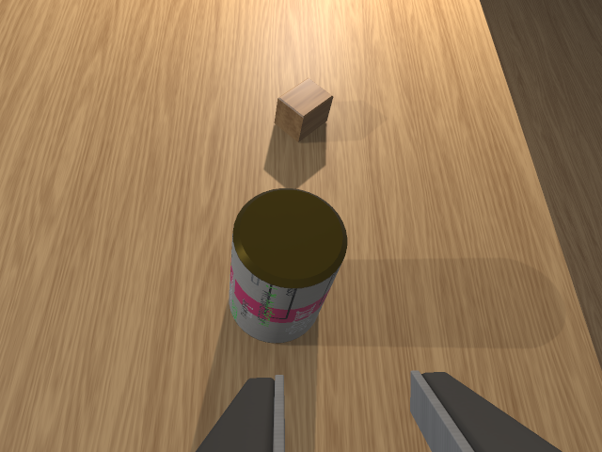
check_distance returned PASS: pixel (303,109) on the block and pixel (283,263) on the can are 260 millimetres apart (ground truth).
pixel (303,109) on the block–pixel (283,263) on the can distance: 260 millimetres
